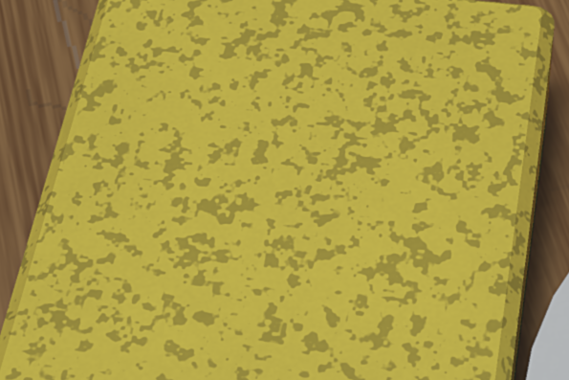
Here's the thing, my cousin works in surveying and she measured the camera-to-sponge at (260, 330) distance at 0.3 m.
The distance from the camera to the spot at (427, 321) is 0.3 m.
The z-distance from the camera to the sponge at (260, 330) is 0.3 m.
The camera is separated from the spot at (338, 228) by 0.31 m.
